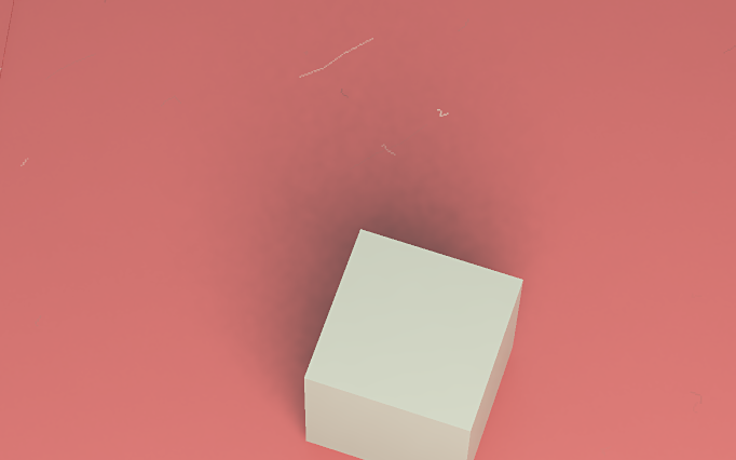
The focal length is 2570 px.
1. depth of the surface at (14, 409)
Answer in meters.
Approx. 0.393 m.
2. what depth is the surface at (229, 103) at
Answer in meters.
Approx. 0.416 m.
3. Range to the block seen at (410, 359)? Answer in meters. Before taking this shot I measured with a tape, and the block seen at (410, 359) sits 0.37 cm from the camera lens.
It looks closer to 0.37 m, so I'd double-check that 0.37 cm.
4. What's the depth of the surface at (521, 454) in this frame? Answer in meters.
Approx. 0.391 m.
